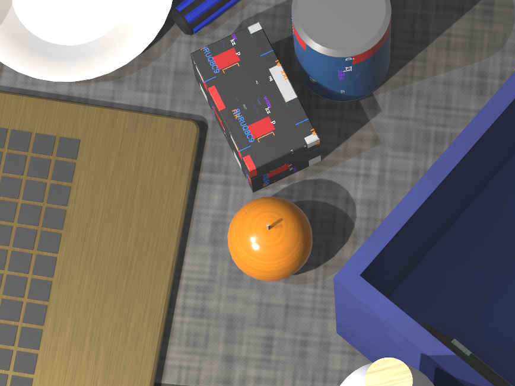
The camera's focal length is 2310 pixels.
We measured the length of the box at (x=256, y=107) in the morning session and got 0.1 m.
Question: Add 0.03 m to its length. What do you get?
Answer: 0.13 m

